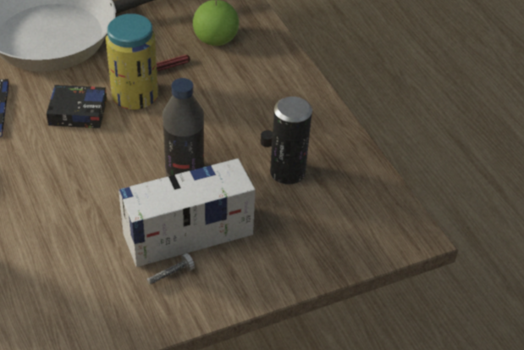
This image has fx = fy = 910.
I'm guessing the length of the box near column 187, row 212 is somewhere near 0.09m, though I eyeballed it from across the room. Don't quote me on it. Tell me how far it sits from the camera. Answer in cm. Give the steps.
Real size ≈ 18.5 cm
Opposite edges: (123, 229), (254, 193)
Size in the image = √((254 − 123)² + (229 − 193)²) = 136 px
Depth = focal length × real size ÷ size in the image = 910 × 18.5 ÷ 136 = 123.8 cm
